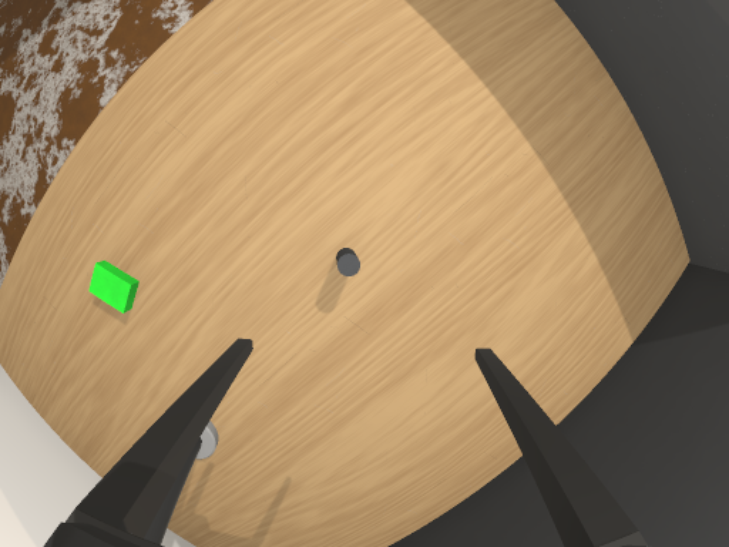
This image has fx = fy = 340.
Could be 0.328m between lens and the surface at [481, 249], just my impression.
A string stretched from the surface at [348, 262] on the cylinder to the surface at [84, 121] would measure 1.287m.
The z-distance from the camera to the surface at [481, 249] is 0.45m.
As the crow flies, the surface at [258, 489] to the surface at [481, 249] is 0.536m.
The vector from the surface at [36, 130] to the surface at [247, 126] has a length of 1.362m.
